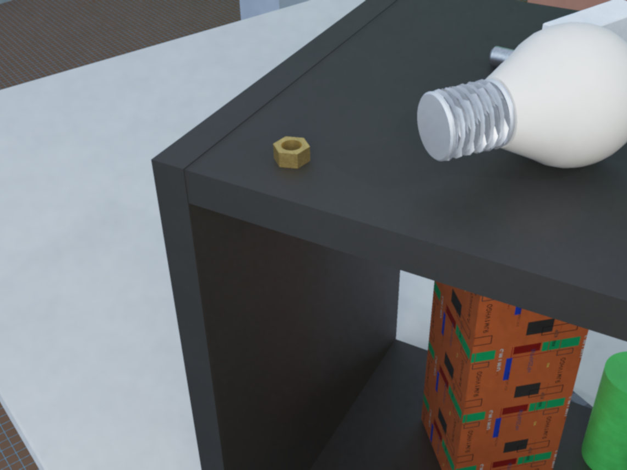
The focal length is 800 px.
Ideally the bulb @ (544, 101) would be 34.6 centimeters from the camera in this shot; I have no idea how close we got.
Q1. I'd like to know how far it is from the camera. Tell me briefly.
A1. The depth of the bulb @ (544, 101) is 27.5 centimeters.

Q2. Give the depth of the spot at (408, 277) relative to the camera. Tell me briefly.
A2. The camera depth at the spot at (408, 277) is 74 centimeters.

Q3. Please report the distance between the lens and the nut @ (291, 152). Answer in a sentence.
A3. The z-distance from the camera to the nut @ (291, 152) is 30.8 centimeters.

